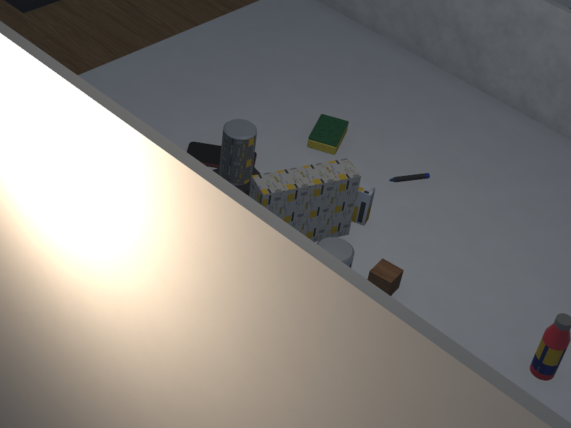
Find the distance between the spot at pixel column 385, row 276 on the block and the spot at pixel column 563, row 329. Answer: 1.1 ft
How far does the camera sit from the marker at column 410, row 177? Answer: 7.1 ft
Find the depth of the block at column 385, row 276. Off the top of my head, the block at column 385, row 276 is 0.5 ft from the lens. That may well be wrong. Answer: 6.1 ft
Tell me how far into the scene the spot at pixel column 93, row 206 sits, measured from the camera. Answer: 4.8 ft
